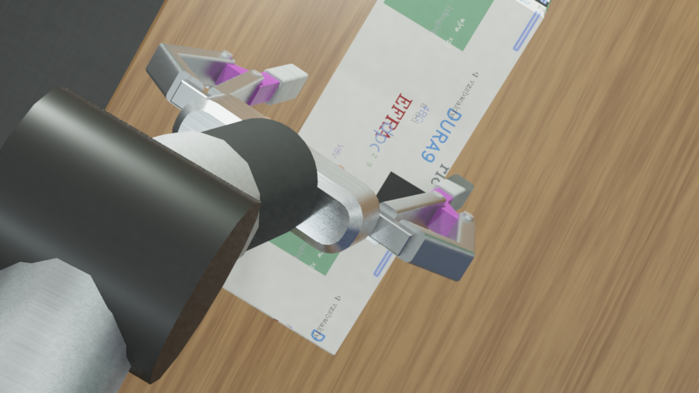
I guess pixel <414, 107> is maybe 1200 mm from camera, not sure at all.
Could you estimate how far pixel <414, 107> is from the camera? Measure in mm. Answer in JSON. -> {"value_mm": 899}
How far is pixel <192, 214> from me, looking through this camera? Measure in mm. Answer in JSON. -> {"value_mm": 628}
